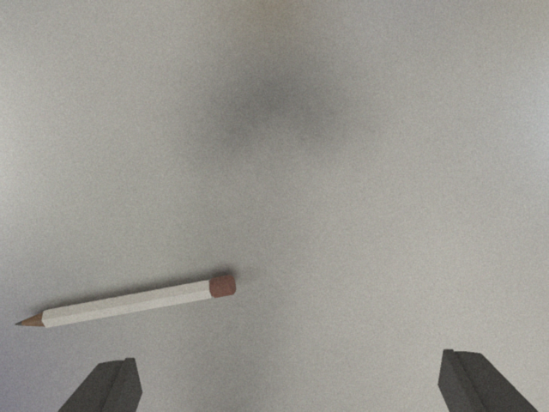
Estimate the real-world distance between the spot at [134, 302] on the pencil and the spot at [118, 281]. Between the spot at [134, 302] on the pencil and the spot at [118, 281], the distance is 12 mm.
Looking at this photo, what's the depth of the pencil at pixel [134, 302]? Relative to the camera, the pencil at pixel [134, 302] sits at a depth of 168 mm.
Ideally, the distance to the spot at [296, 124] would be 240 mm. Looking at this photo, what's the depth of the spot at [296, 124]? The spot at [296, 124] sits 145 mm from the camera.
